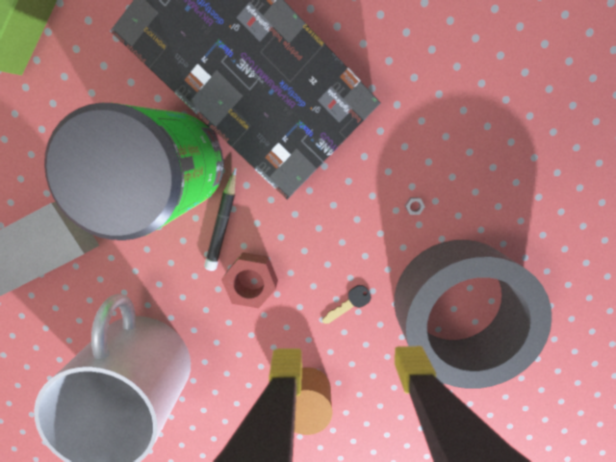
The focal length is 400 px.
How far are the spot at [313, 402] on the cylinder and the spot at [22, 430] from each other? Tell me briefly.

Around 28.6 cm, point to point.

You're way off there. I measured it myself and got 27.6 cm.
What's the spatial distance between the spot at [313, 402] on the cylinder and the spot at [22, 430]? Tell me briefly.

27.6 cm

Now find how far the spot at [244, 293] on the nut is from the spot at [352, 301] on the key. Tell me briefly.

I get 8.8 cm.

